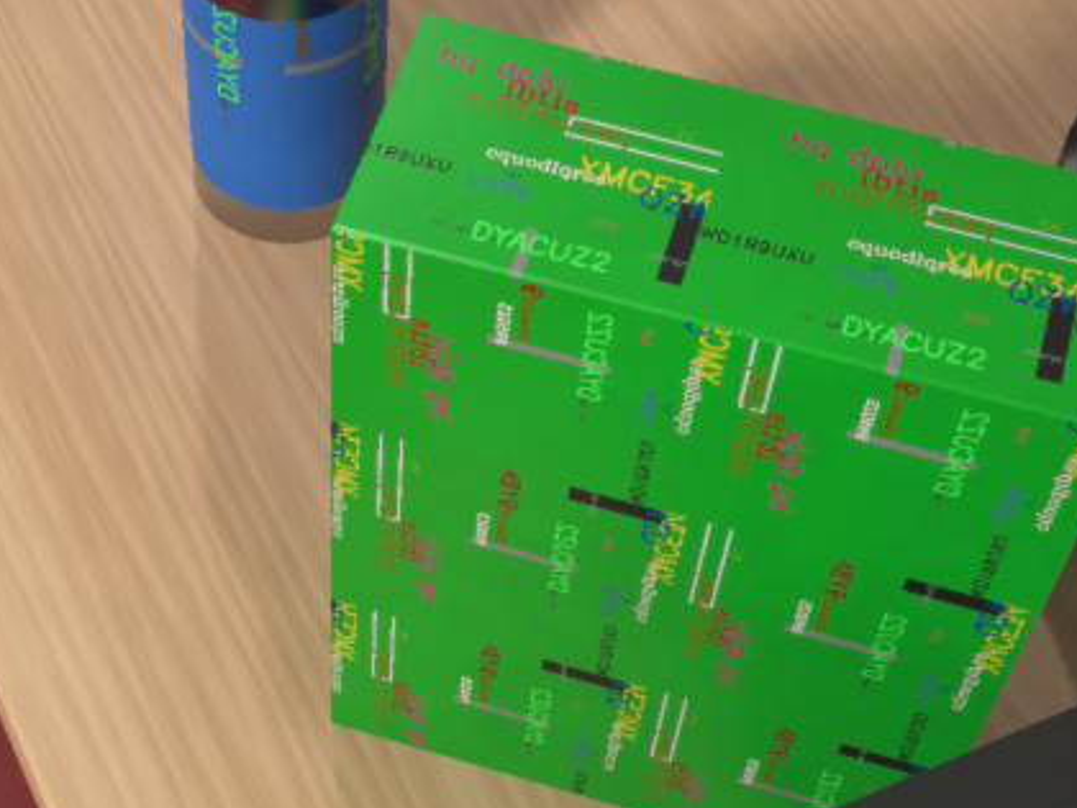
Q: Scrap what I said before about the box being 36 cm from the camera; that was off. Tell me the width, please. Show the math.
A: Depth ≈ 46.2 cm
Opposite edges: (333, 366), (1070, 546)
Size in the image = sqrt((1070 - 333)^2 + (546 - 366)^2) = 759 px
Focal length ≈ 2320 px
Physical size = depth * size in the image / focal length = 46.2 * 759 / 2320 = 15.1 cm
